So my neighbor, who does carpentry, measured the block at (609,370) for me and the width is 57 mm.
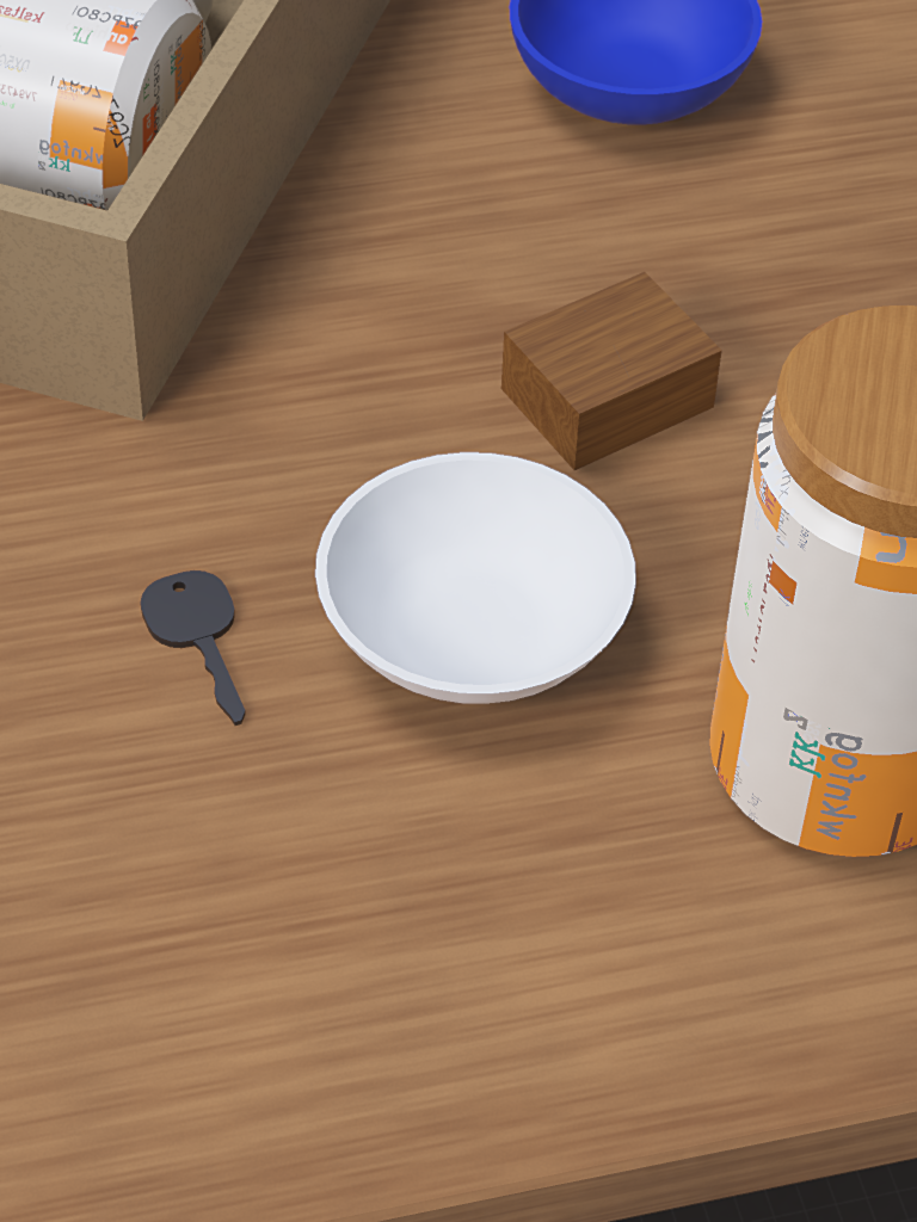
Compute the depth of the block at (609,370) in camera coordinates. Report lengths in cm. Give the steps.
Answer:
Physical size ≈ 5.7 cm (as stated)
Endpoints: (520, 409), (699, 328)
Size in the image = sqrt((699 - 520)^2 + (409 - 328)^2) = 196 px
Focal length ≈ 2660 px
Distance = focal length * physical size / size in the image = 2660 * 5.7 / 196 = 77.4 cm
